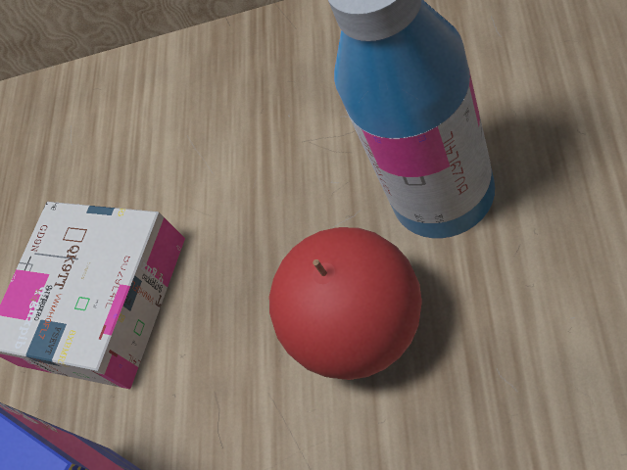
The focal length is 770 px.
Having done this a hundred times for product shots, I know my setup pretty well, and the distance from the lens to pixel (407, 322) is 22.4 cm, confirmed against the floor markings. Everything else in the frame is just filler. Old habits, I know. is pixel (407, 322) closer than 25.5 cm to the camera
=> yes
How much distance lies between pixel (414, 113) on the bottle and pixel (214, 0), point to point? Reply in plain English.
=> It comes to 32.2 cm.
